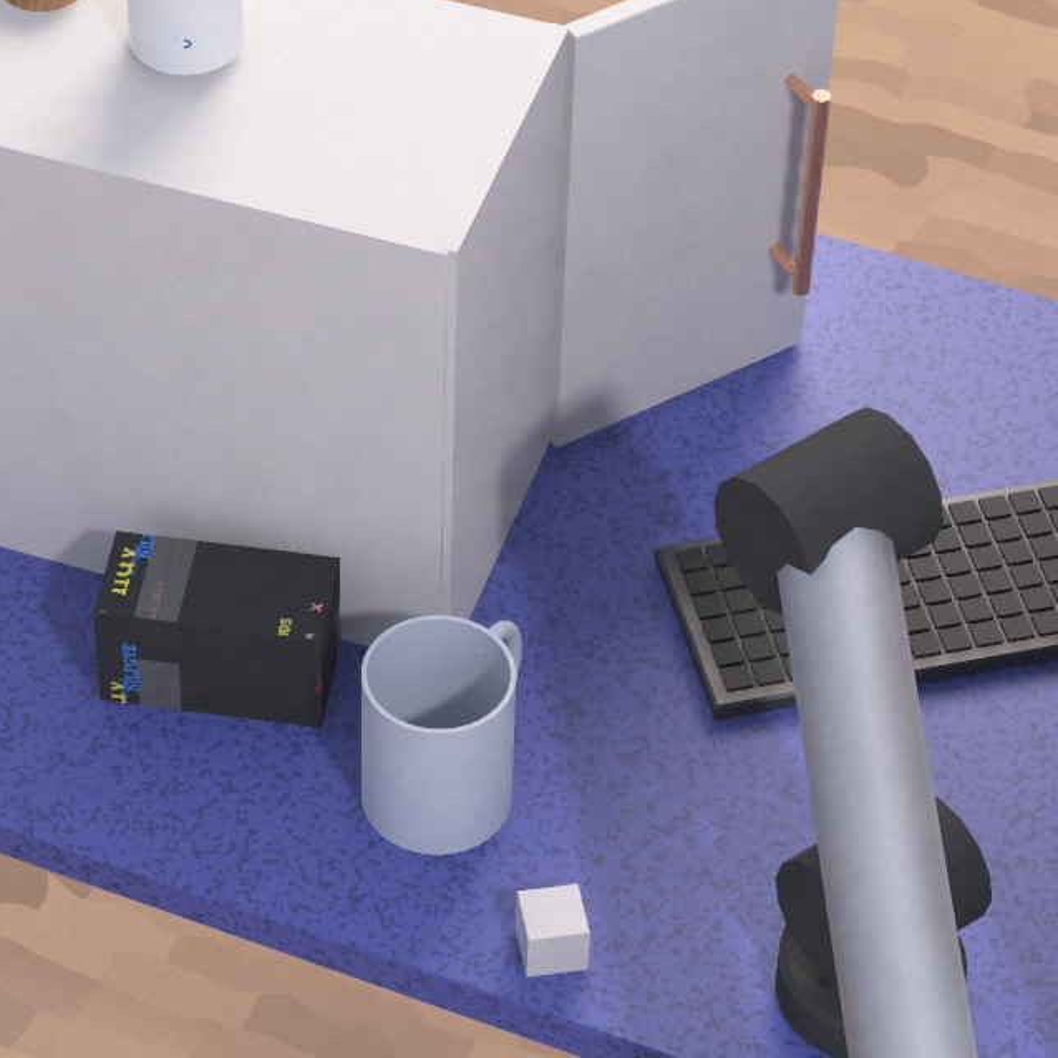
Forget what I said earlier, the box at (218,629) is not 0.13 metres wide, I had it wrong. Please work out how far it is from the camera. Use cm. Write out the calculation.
Real size ≈ 9.9 cm
Edge pixels: (206, 711), (227, 544)
Size in the image = √((227 − 206)² + (711 − 544)²) = 168 px
Focal length ≈ 4020 px
Distance from the camera = focal length × real size ÷ size in the image = 4020 × 9.9 ÷ 168 = 236.9 cm
